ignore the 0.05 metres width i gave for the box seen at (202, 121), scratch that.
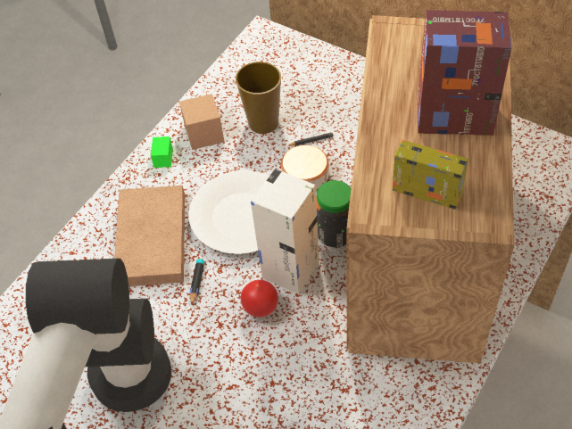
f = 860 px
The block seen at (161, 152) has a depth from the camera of 1.52 metres.
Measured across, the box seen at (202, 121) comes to 0.06 metres.
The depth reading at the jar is 1.37 metres.
